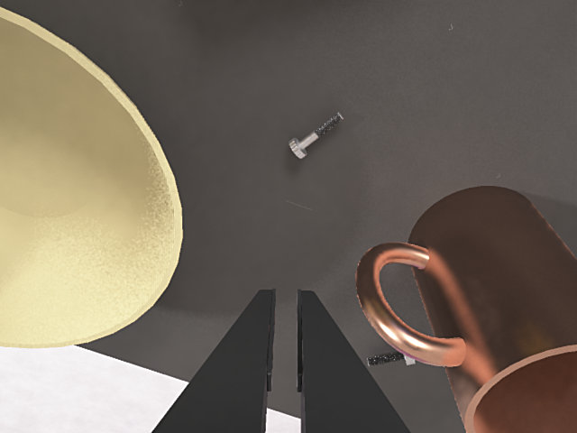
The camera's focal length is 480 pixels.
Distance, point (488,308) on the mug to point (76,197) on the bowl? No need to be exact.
0.19 meters.
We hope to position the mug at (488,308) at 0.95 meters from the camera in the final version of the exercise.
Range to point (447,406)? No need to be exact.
0.33 meters.
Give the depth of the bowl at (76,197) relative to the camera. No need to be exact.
0.23 meters.
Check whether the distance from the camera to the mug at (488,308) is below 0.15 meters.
No.
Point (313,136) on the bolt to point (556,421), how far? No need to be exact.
0.16 meters.
